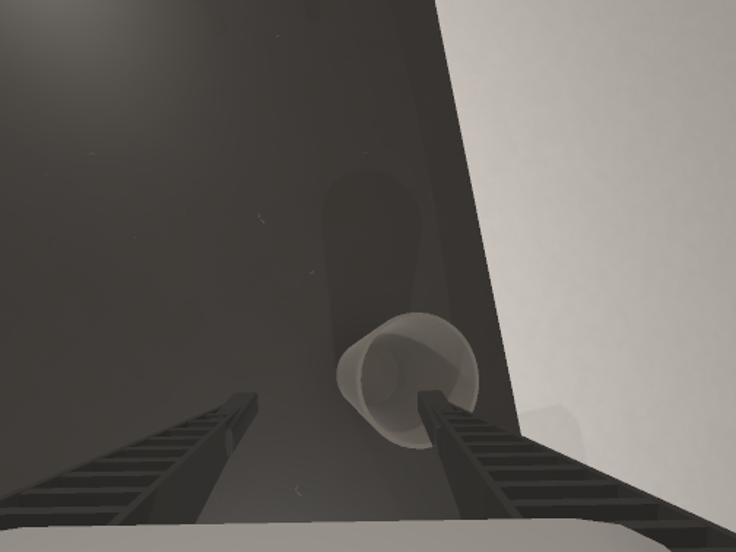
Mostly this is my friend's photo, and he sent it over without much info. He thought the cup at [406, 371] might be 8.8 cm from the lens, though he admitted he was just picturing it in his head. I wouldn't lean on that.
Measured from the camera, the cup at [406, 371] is 35.8 cm away.
